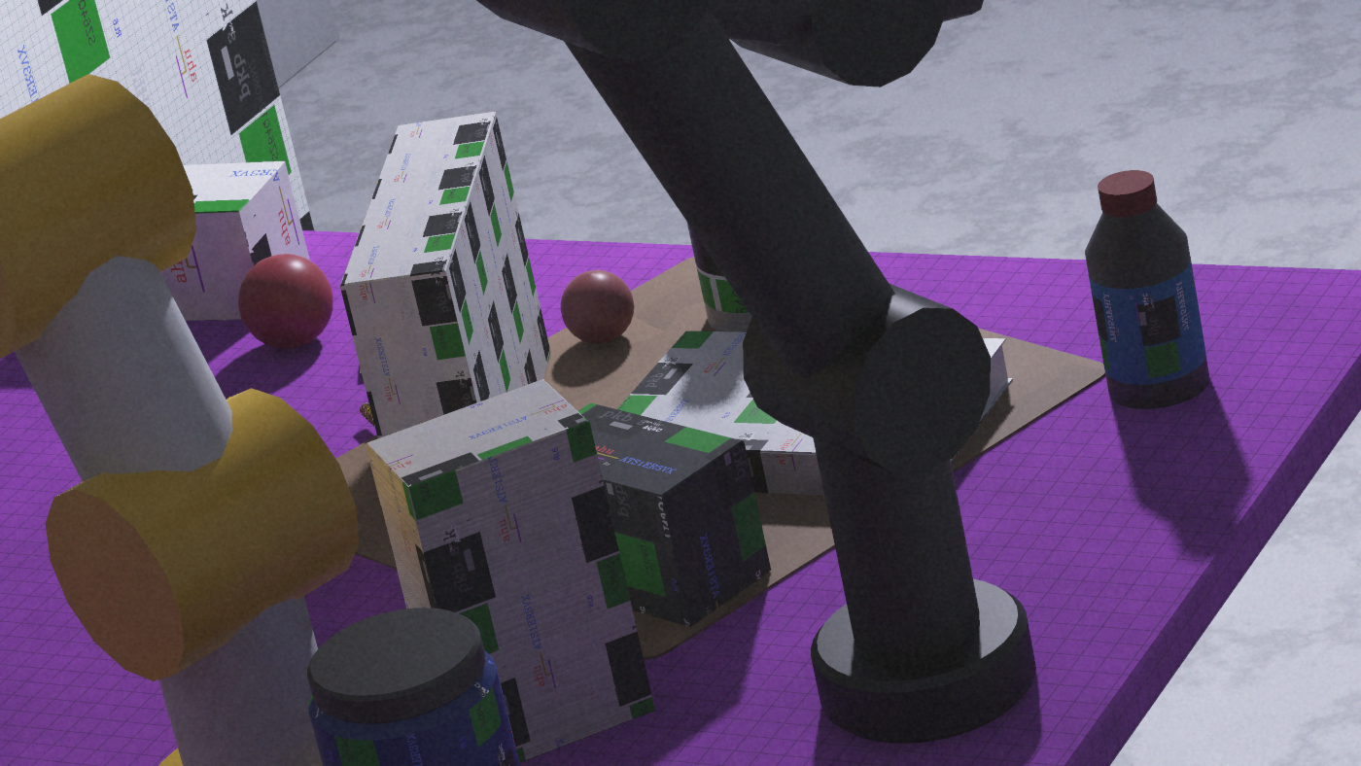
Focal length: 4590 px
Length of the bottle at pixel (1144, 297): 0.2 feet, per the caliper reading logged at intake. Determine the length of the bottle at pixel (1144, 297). 0.2 feet
